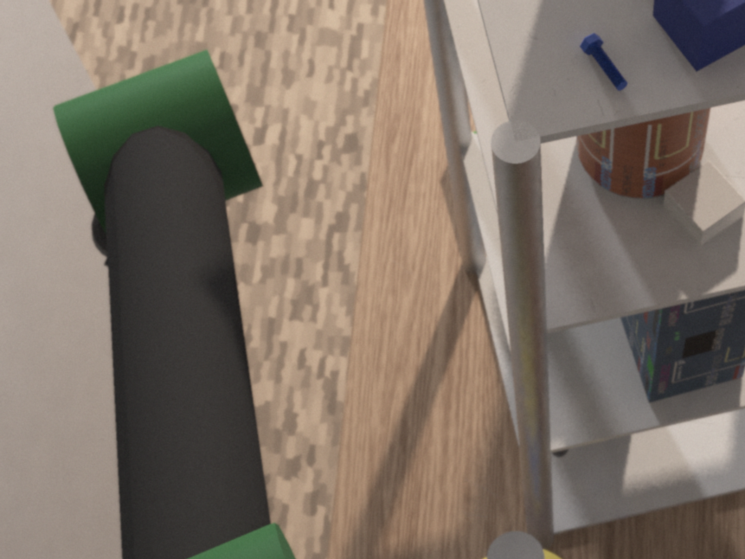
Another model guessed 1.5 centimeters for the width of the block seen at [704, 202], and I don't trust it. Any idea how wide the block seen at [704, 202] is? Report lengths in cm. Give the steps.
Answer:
Depth ≈ 75.2 cm
Edges: (681, 223), (727, 182)
Size in the image = √((727 − 681)² + (223 − 182)²) = 62 px
Focal length ≈ 1500 px
Physical size = depth × size in the image / focal length = 75.2 × 62 / 1500 = 3.1 cm
